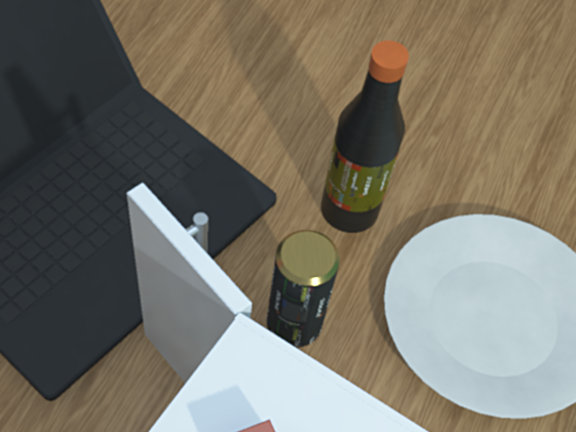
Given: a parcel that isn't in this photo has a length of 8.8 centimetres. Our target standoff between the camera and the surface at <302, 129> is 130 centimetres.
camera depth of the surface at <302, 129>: 99.1 centimetres
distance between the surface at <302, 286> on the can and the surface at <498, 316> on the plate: 23.7 centimetres
